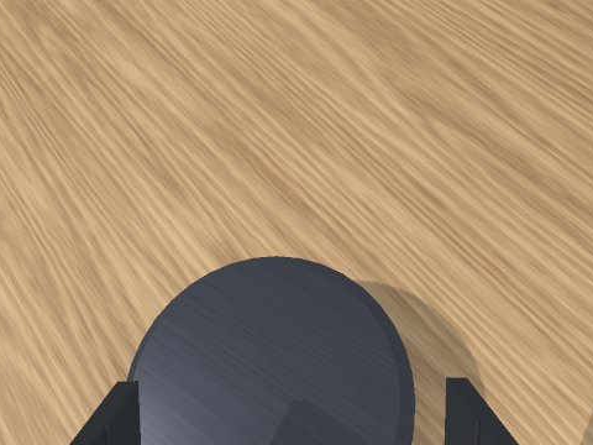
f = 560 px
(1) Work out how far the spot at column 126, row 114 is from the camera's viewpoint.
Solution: 257 millimetres.
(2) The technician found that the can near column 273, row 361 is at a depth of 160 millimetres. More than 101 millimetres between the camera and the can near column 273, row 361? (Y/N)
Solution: Y.
